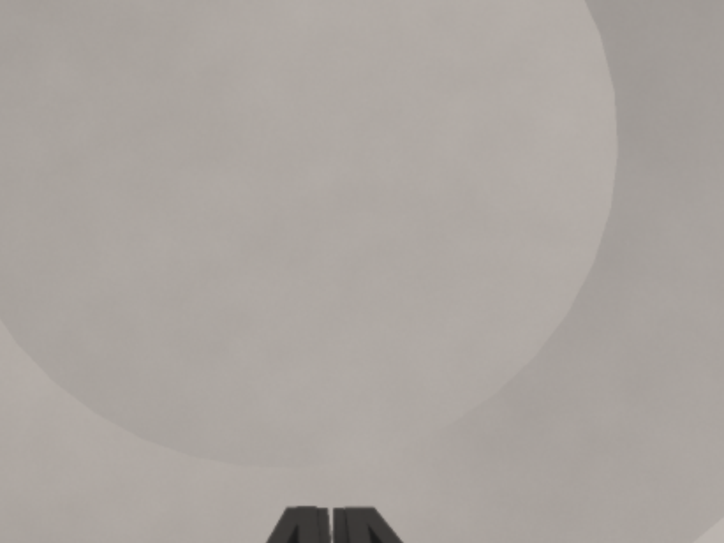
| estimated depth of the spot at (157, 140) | 21.8 cm. |
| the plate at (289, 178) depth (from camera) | 22.3 cm. |
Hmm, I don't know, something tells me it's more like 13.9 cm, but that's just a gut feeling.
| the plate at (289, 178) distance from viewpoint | 22.3 cm. |
